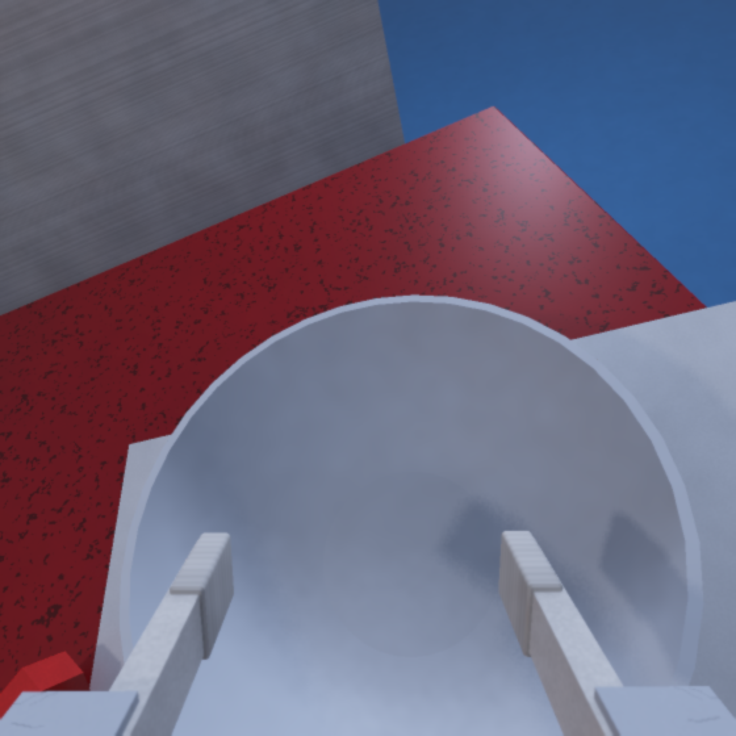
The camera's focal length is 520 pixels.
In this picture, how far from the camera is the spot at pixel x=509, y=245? 261 mm.
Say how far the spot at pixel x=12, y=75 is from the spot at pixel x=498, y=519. 553 mm.
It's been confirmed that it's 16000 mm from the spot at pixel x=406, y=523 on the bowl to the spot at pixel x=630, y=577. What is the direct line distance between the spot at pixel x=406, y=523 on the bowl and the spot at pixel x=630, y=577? That 16000 mm doesn't fit this picture. I'd estimate 76 mm.
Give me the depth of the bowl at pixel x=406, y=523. 190 mm.
